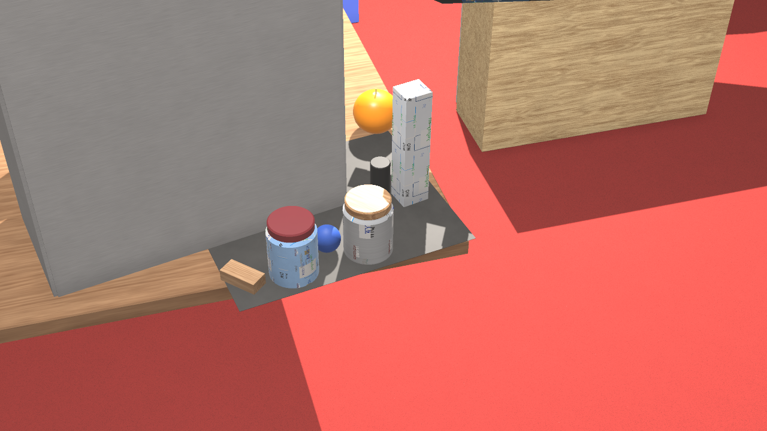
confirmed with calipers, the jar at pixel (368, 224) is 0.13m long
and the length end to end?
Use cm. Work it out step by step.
Physical span = 13.0 cm (as stated)
There's nothing to calculate: the length is 13.0 cm.
